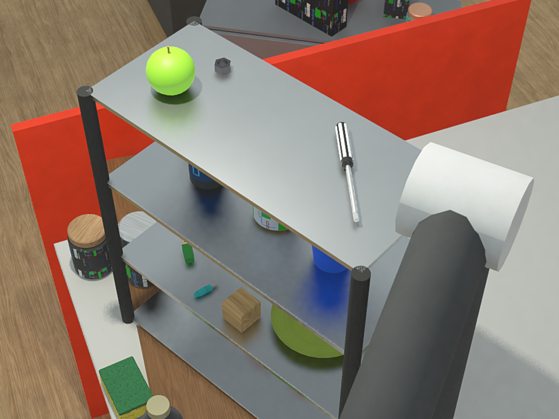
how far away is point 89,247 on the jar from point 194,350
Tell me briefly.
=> About 23.7 cm.
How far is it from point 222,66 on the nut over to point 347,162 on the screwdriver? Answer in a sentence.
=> It's about 23.9 cm.
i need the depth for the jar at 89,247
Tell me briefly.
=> Depth: 154.9 cm.
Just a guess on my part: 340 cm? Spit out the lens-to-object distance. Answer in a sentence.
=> The jar at 89,247 sits about 154.9 cm away.
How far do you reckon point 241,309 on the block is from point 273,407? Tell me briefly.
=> Somewhere around 20.2 cm.
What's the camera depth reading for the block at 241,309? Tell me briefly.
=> Depth: 132 cm.
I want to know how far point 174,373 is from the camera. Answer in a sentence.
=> That's 148.8 cm.
